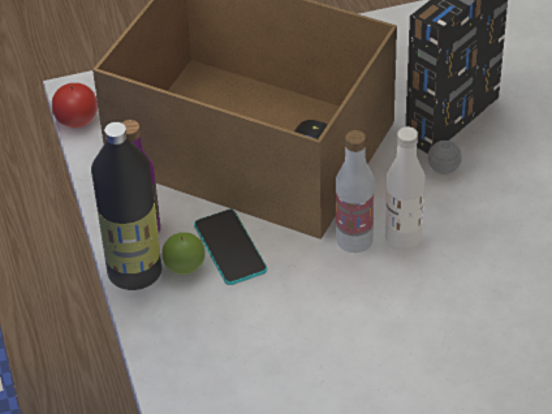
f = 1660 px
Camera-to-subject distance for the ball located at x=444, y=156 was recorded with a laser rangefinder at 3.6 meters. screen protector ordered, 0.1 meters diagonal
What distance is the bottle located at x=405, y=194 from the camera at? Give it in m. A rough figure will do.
Around 3.4 meters
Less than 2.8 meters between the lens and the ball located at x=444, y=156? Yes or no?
No
